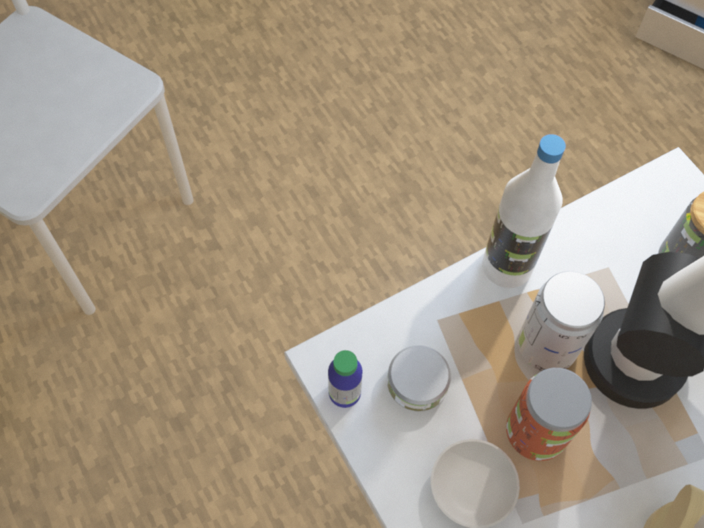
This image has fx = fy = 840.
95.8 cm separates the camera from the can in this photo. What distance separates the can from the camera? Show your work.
Distance from the camera = 95.8 cm (as stated)
So the depth is 95.8 cm.
